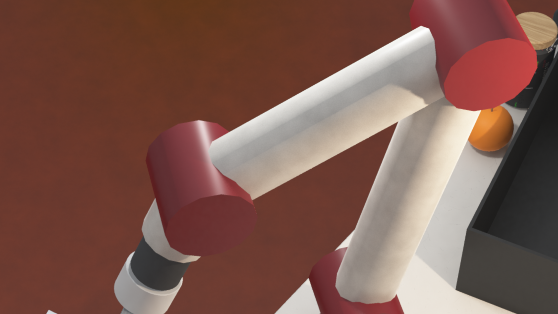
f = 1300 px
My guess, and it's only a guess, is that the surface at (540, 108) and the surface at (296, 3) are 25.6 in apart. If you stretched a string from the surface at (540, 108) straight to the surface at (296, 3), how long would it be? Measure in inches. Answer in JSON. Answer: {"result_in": 52}
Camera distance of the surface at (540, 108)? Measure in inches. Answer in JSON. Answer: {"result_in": 68}
